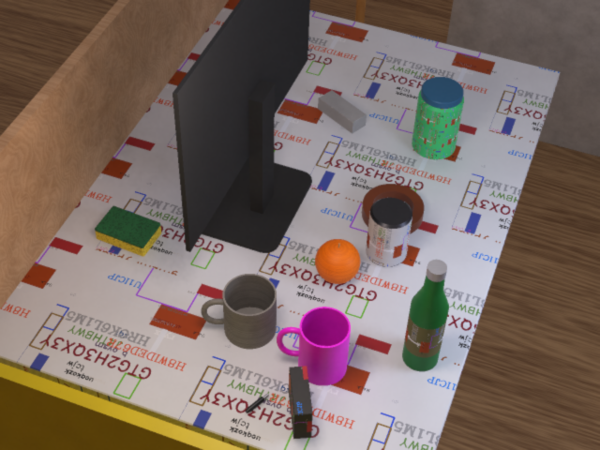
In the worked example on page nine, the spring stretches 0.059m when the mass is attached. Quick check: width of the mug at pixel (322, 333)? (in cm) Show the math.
Distance ≈ 164.1 cm
Edges: (298, 365), (348, 321)
Span in the image = √((348 − 298)² + (365 − 321)²) = 67 px
Focal length ≈ 1020 px
Physical span = distance × span in the image ÷ focal length = 164.1 × 67 ÷ 1020 = 10.8 cm
